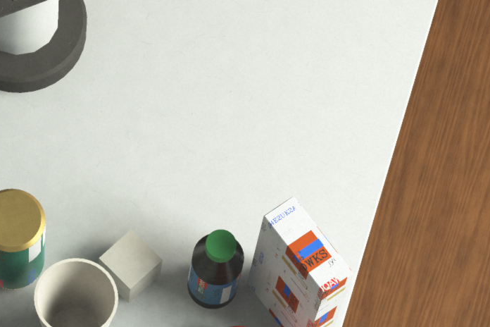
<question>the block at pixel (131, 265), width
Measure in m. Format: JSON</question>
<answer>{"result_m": 0.05}</answer>
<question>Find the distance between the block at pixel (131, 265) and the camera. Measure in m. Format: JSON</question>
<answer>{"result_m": 2.61}</answer>
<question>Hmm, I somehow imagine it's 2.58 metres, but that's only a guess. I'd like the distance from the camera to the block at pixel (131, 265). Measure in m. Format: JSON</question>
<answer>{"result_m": 2.61}</answer>
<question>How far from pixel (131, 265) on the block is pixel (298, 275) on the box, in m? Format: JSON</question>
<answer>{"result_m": 0.2}</answer>
